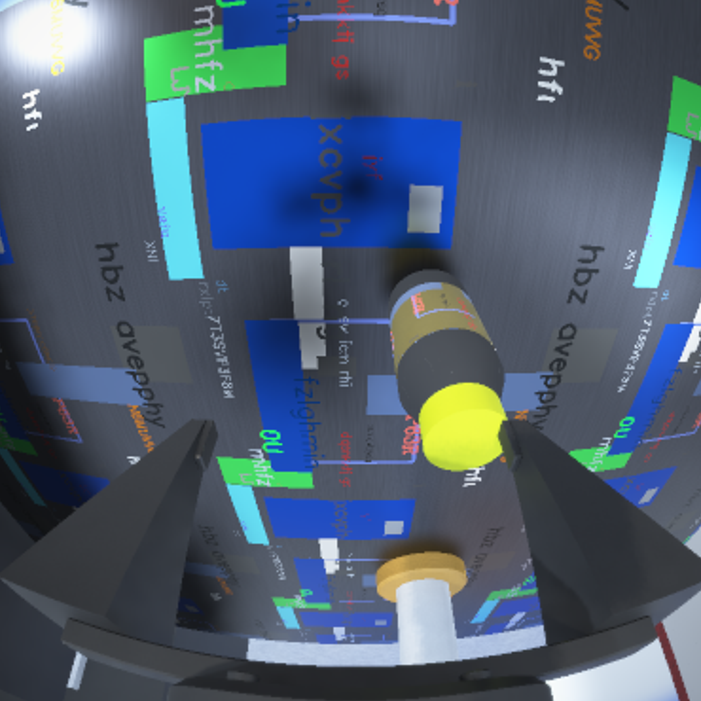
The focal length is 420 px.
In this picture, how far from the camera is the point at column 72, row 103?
15 cm.
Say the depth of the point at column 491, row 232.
19 cm.
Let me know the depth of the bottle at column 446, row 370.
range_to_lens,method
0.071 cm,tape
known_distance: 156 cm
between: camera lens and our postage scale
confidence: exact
That 0.071 cm doesn't fit this picture. I'd estimate 14 cm.
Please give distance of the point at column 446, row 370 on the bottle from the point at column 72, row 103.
21 cm.
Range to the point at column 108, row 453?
29 cm.
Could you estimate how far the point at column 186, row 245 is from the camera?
19 cm.
